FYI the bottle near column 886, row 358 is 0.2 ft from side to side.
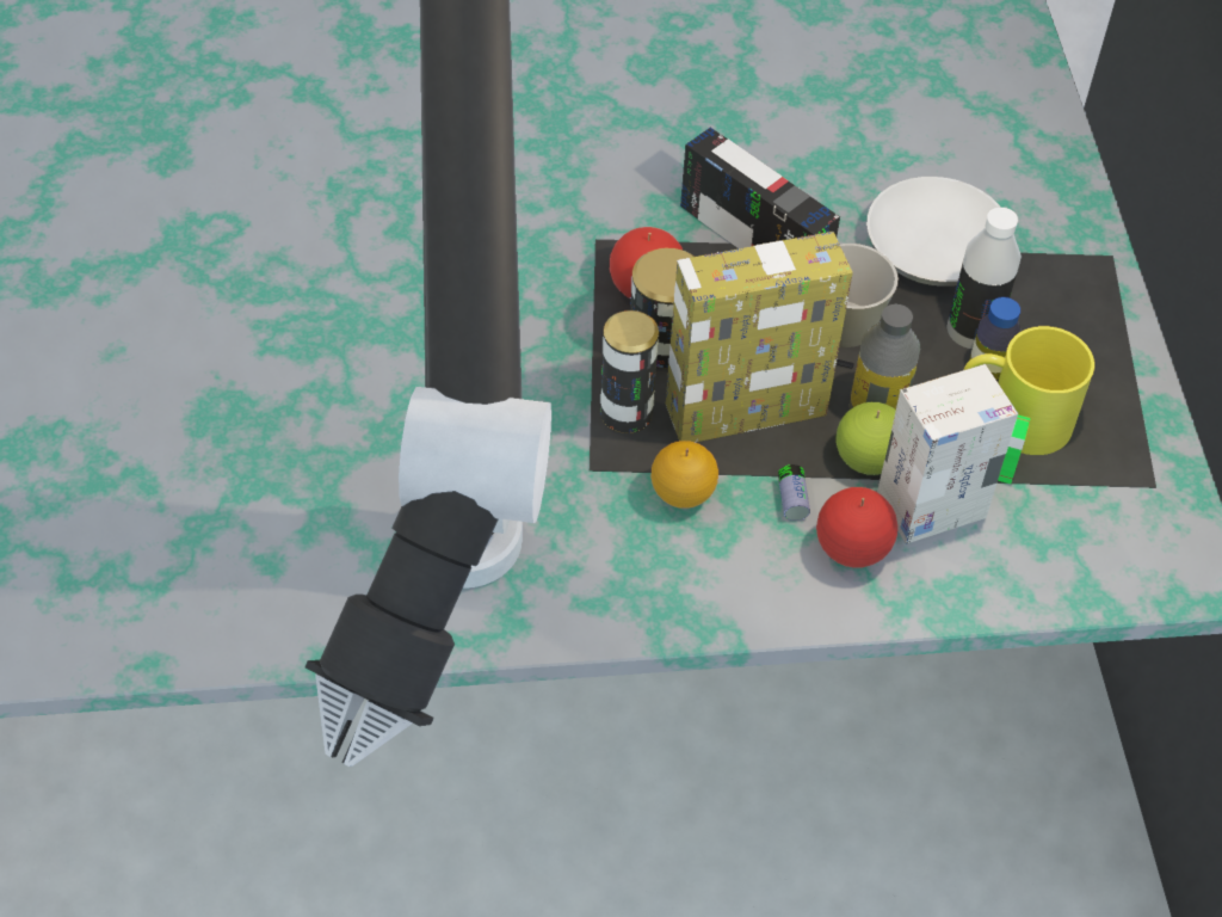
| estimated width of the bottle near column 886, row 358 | 0.2 ft. |
